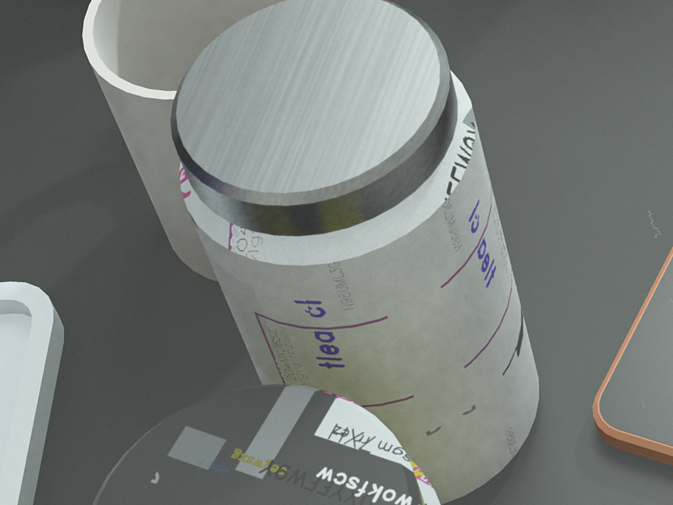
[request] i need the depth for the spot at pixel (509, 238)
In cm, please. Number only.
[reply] 60.4
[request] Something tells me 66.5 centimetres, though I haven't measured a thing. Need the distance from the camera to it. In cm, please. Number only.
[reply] 60.4
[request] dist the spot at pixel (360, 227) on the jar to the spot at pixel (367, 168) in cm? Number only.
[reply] 1.7
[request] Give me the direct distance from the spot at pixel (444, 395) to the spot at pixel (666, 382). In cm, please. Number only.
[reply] 7.4
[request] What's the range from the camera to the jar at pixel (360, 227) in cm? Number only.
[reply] 46.2
